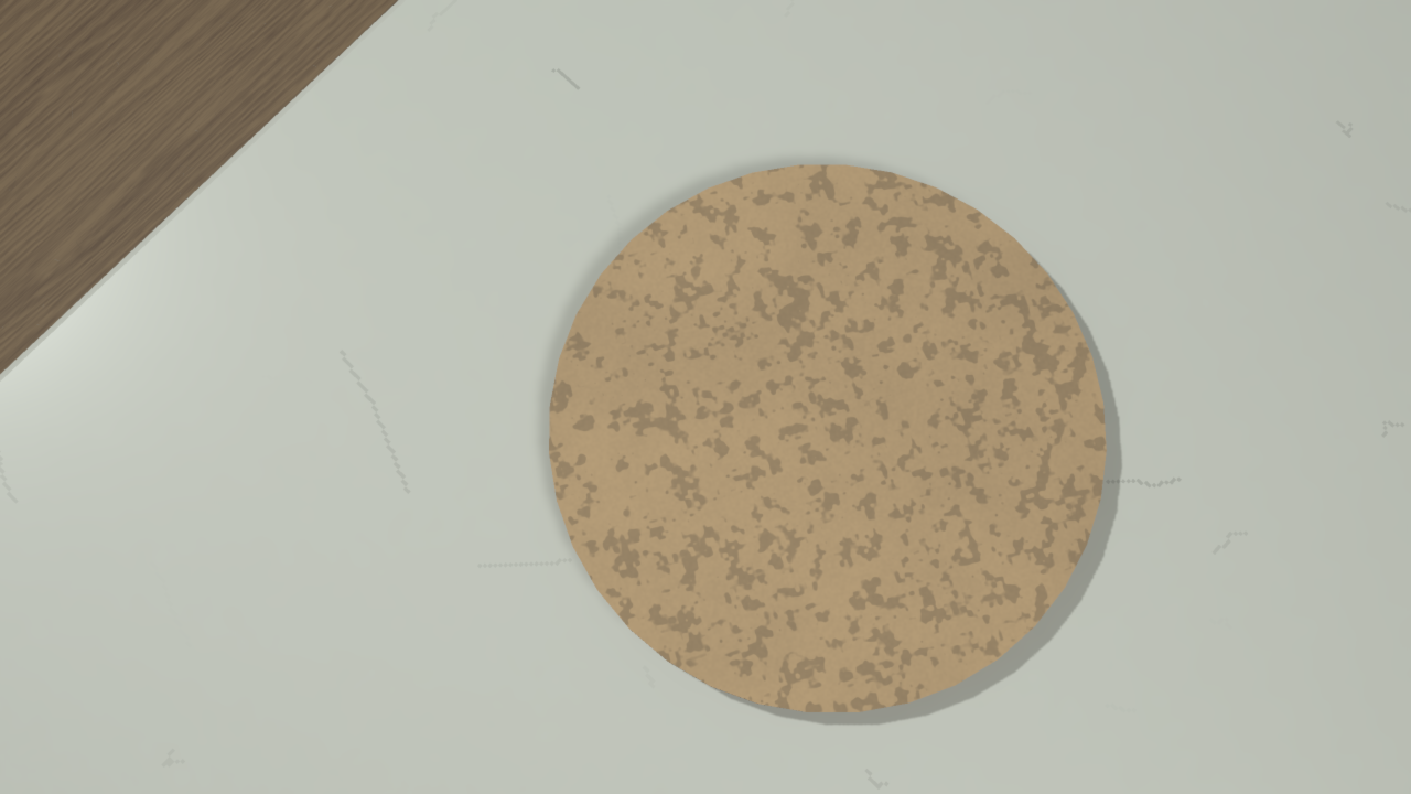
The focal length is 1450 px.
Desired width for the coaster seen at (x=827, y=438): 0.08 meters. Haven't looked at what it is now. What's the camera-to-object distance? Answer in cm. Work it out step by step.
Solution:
Physical size ≈ 9.4 cm
Endpoints: (549, 438), (1105, 438)
Size in pixels = 1105 - 549 = 556 px
Distance = focal length · physical size / size in pixels = 1450 · 9.4 / 556 = 24.5 cm
